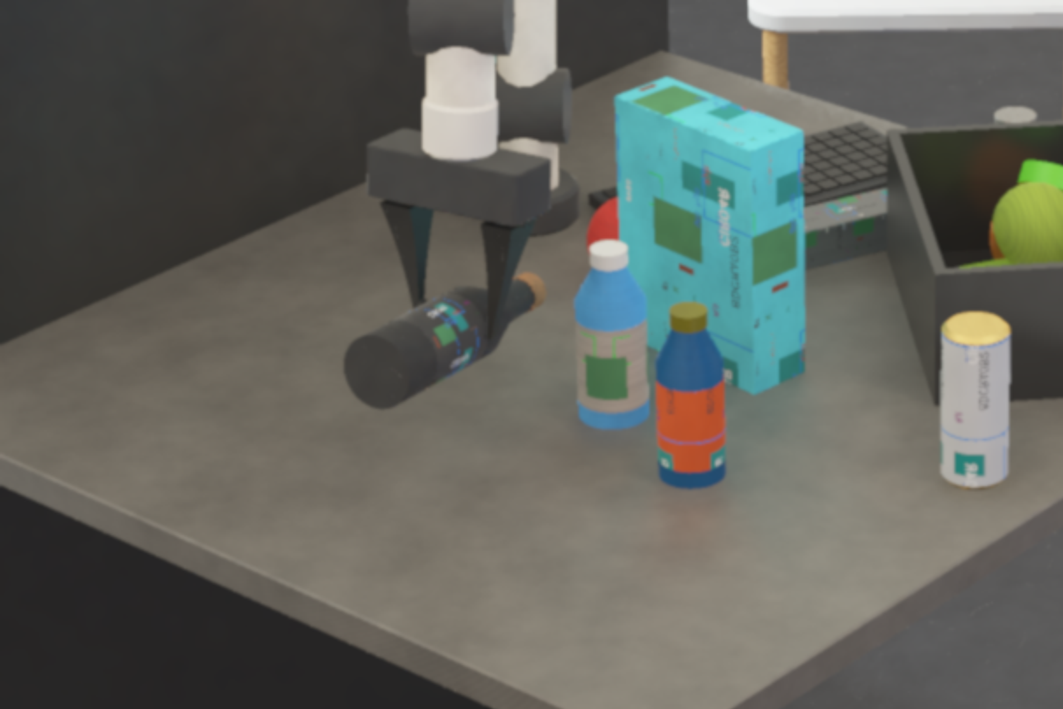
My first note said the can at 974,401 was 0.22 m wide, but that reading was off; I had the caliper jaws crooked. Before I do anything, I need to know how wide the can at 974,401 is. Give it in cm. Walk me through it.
Depth ≈ 310.3 cm
Edge pixels: (943, 400), (1008, 401)
Size in the image = √((1008 - 943)² + (401 - 400)²) = 65 px
Focal length ≈ 3970 px
Physical size = depth · size in the image / focal length = 310.3 · 65 / 3970 = 5.1 cm
